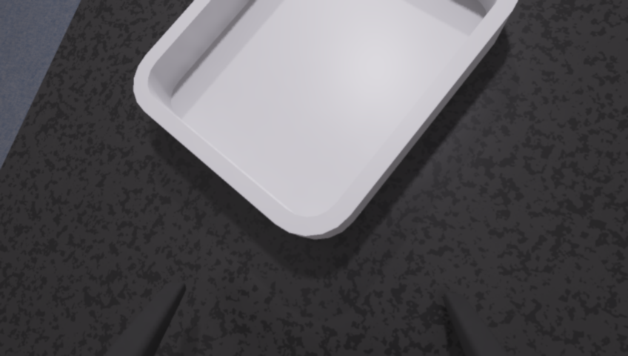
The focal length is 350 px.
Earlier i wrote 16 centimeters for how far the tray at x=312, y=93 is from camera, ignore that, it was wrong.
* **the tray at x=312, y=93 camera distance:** 18 centimeters
